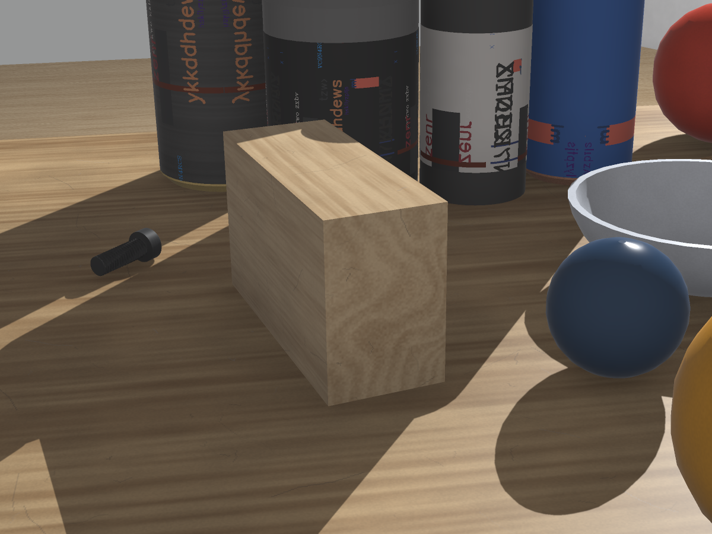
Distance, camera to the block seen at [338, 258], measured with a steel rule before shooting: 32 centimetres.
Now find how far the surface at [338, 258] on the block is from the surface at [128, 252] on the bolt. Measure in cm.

13.9

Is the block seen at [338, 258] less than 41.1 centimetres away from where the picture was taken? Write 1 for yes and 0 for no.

1

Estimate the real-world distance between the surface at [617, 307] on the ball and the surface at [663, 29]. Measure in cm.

477.5

